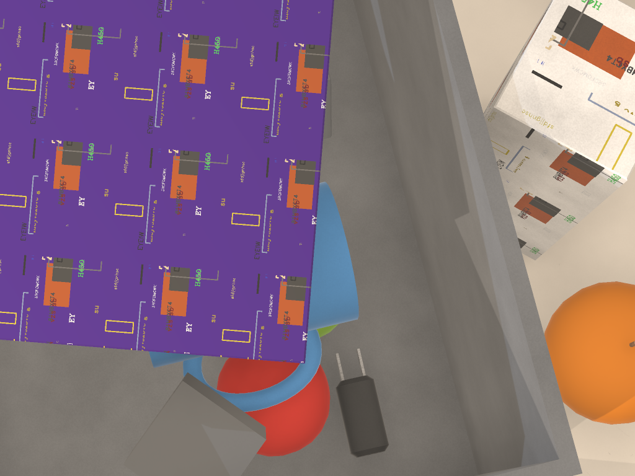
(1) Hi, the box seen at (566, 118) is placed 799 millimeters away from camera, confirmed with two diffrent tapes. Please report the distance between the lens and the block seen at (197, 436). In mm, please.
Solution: It's 835 mm away.
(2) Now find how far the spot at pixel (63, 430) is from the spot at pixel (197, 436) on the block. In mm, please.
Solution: 192 mm
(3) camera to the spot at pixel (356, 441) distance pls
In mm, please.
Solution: 981 mm from the camera.
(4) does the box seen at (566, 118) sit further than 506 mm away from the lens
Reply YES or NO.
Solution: YES
